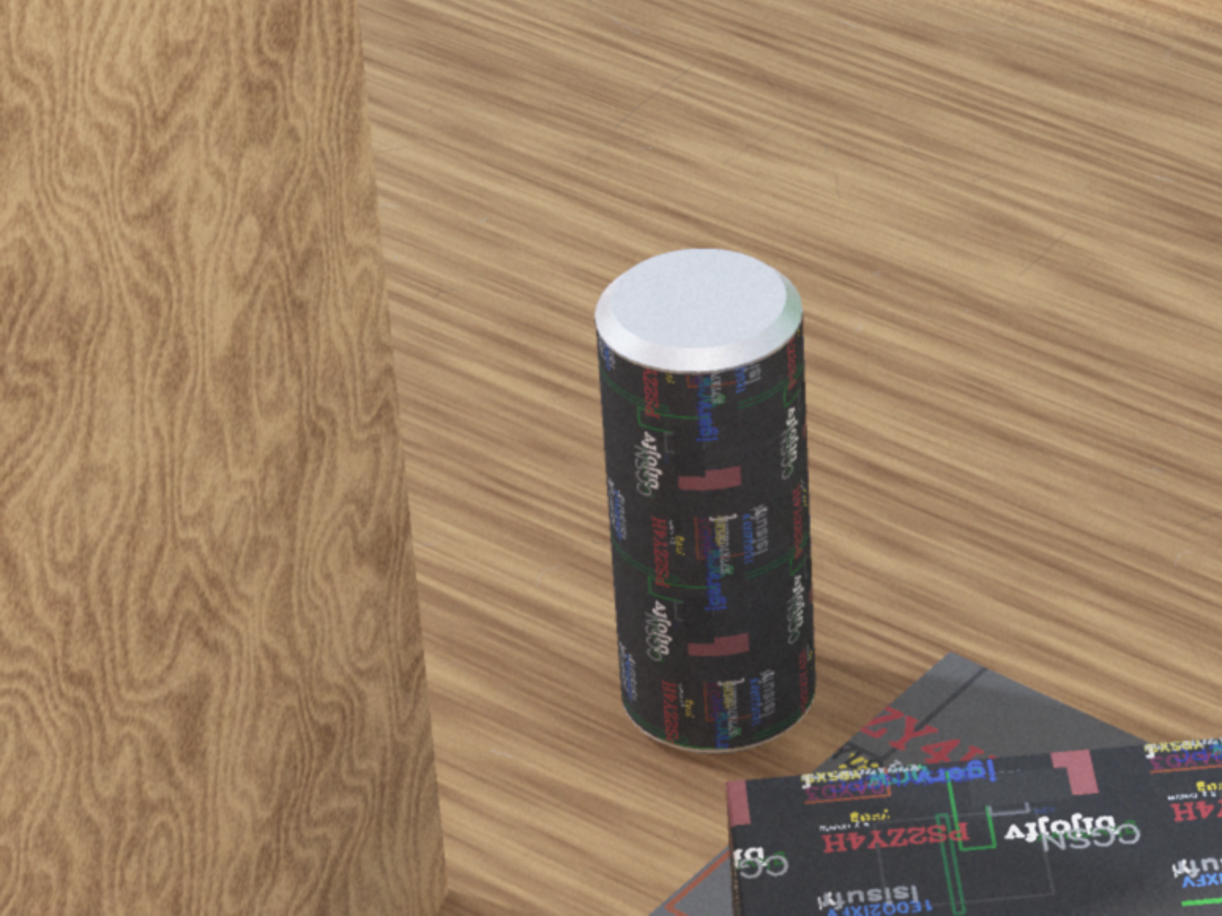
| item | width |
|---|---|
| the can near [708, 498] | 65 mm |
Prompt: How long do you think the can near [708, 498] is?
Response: The true length of the can near [708, 498], not its pixel size, is 175 mm.

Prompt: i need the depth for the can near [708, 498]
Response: The z-distance from the camera to the can near [708, 498] is 1418 mm.

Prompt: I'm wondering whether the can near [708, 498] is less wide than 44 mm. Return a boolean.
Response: false

